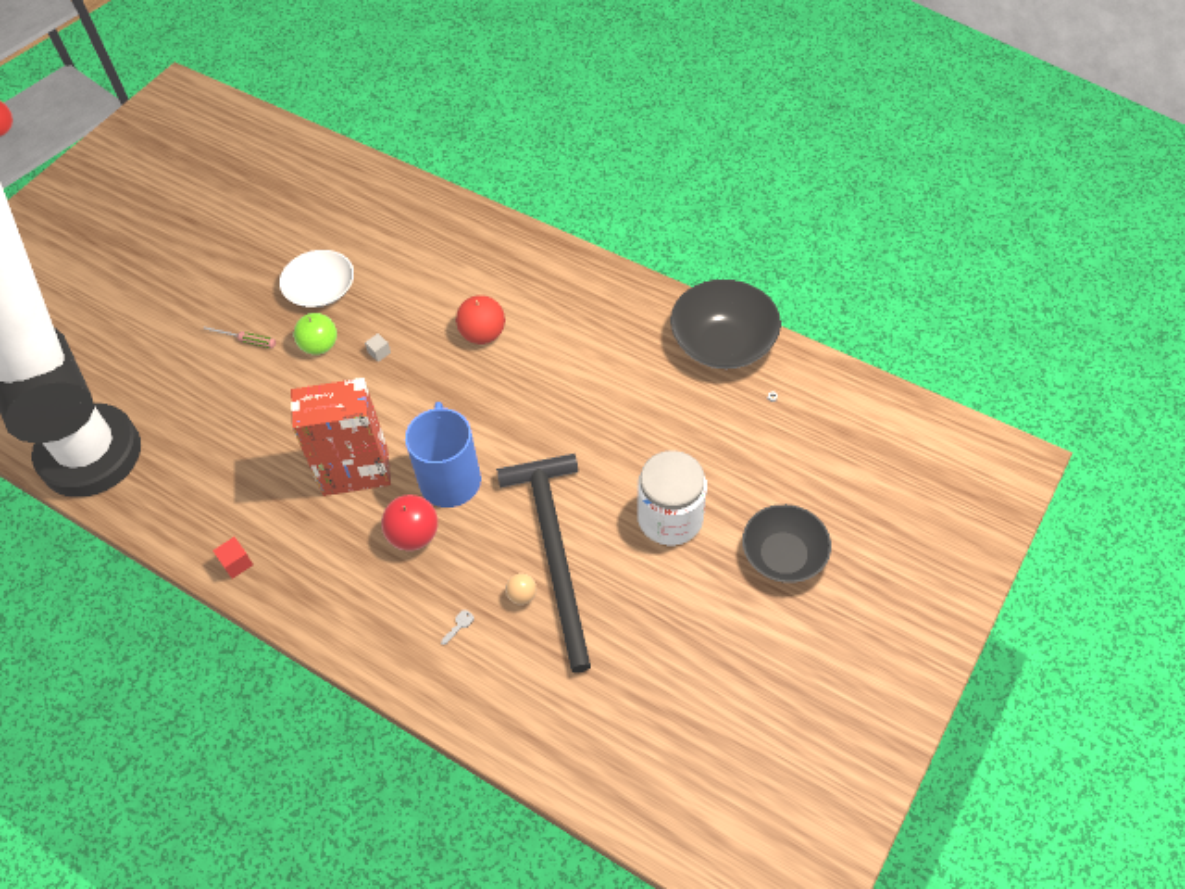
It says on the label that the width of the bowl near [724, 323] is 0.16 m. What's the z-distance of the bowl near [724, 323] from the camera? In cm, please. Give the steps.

Physical size ≈ 16.0 cm (as stated)
Edge pixels: (671, 324), (780, 324)
Size in the image = 780 − 671 = 109 px
Focal length ≈ 1140 px
Distance from the camera = focal length × physical size / size in the image = 1140 × 16.0 / 109 = 167.3 cm
